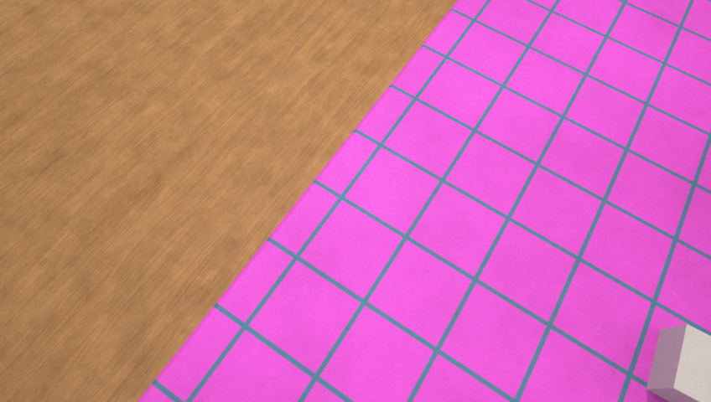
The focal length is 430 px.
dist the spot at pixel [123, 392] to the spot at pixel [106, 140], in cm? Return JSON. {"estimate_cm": 61.1}
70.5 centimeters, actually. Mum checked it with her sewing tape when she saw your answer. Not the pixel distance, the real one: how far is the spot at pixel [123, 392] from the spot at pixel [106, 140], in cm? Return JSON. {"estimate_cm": 70.5}
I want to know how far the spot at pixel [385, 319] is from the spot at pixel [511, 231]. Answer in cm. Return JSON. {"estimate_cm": 9.1}
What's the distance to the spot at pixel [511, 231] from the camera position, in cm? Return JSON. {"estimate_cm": 25.1}
